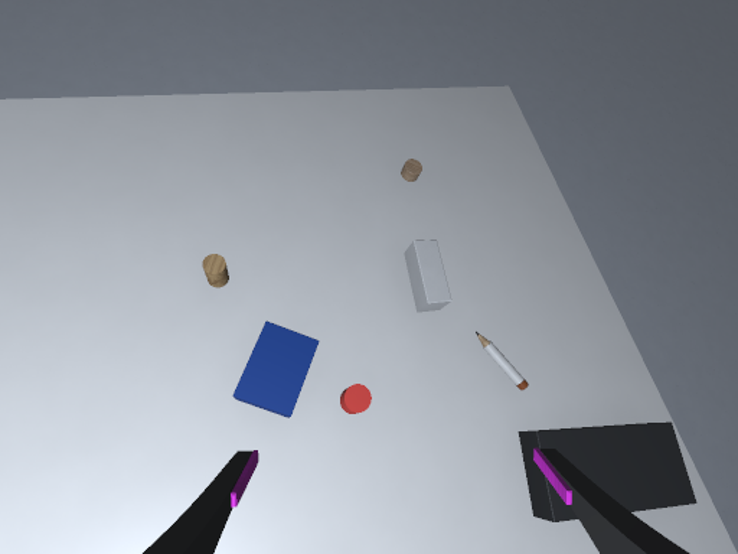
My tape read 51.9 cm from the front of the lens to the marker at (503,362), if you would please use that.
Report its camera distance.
51.9 cm

